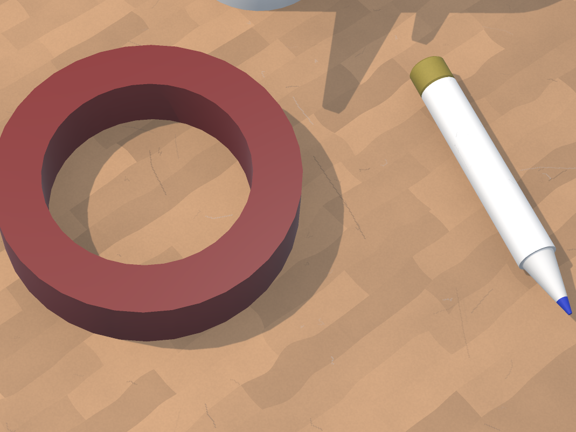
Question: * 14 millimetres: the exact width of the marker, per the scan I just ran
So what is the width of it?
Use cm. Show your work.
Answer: True size = 1.4 cm (from the question)
No estimate is needed, so the answer is 1.4 cm.
